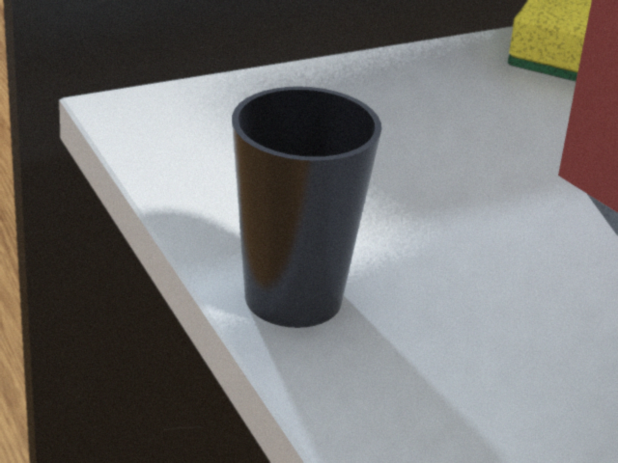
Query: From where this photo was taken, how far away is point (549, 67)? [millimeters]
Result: 886
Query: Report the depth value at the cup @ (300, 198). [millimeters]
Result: 607
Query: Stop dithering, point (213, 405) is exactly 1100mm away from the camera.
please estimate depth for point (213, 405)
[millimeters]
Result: 1100
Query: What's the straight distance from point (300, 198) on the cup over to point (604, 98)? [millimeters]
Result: 164
